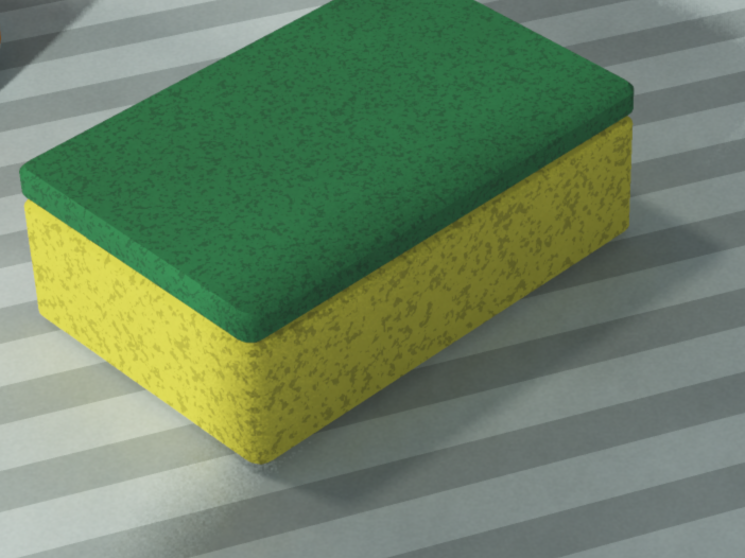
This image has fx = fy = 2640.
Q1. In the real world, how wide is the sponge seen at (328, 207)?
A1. 64mm

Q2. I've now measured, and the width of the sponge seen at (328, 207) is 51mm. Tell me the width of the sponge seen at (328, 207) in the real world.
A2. 51mm

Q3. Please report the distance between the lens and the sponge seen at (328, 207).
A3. 334mm

